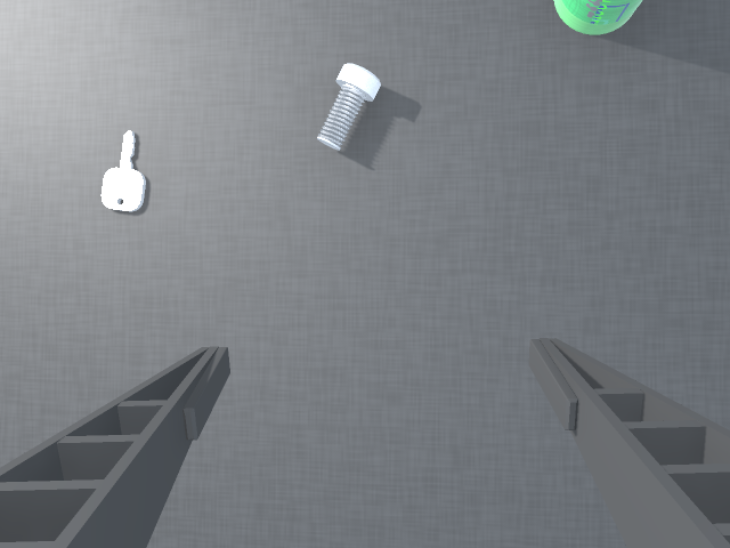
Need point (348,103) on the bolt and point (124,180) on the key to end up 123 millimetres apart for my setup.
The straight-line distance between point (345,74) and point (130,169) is 148 millimetres.
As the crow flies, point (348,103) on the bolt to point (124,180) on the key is 149 millimetres.
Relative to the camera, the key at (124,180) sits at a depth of 396 millimetres.
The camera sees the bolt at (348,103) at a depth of 367 millimetres.
